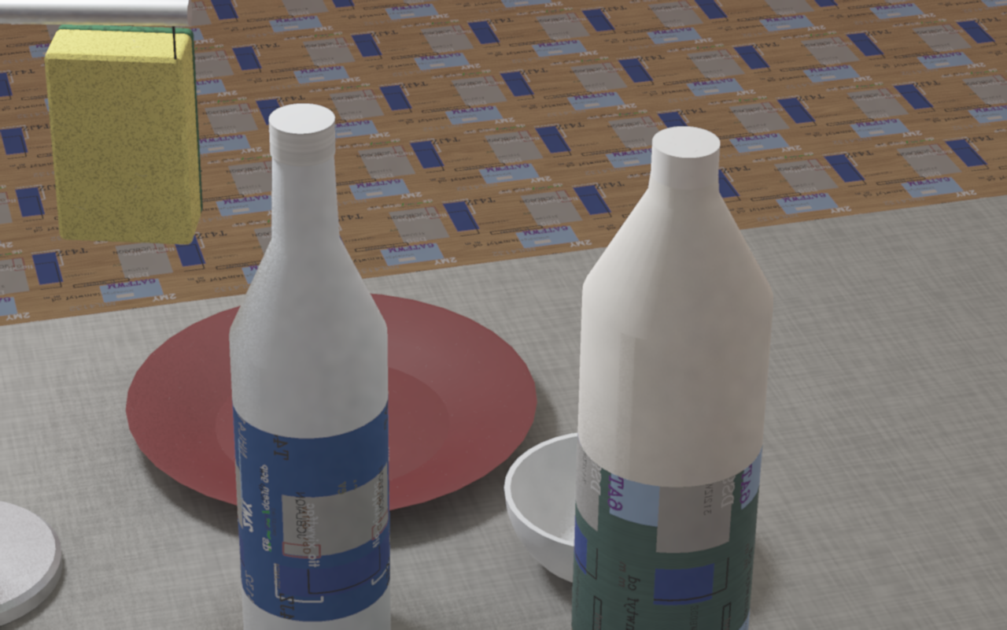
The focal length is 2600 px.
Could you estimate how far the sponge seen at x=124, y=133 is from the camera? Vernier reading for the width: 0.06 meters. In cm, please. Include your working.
Actual size ≈ 6.0 cm (your figure)
Edge pixels: (51, 138), (198, 130)
Apparent size = √((198 - 51)² + (138 - 130)²) = 147 px
Depth = focal length · actual size / apparent size = 2600 · 6.0 / 147 = 106.1 cm
